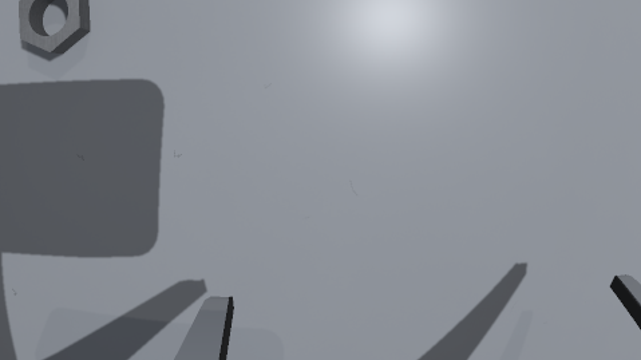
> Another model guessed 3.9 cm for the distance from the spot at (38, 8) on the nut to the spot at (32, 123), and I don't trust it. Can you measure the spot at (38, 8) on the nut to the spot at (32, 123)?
2.9 cm.
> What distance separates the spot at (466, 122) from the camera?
11.6 cm.
